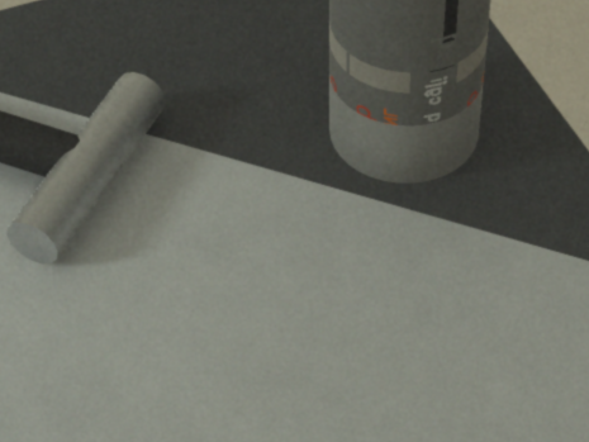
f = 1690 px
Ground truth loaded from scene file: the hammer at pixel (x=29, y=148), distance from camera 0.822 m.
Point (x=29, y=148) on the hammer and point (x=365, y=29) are 0.177 m apart.
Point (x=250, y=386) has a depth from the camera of 0.752 m.
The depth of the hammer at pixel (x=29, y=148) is 0.822 m.
